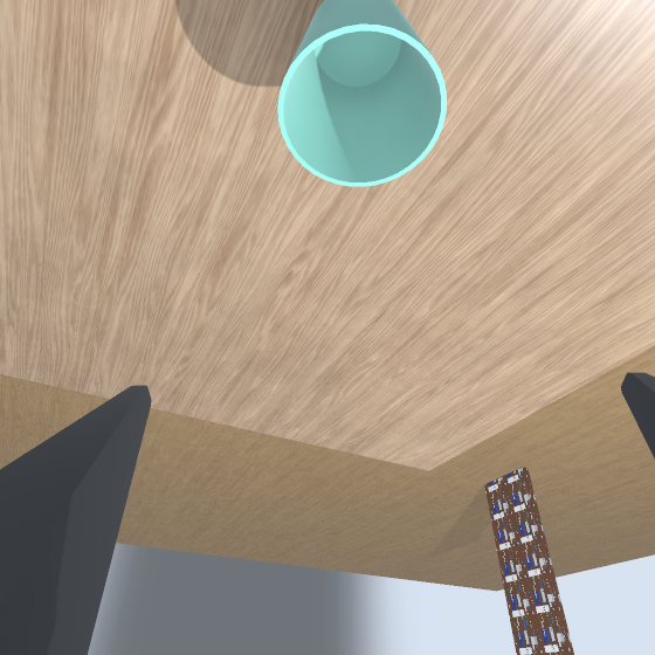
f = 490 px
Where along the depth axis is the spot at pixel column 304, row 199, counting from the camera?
About 0.43 m

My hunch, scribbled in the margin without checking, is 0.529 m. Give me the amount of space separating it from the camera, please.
About 0.43 m

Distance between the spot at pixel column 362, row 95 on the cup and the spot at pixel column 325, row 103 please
About 0.032 m

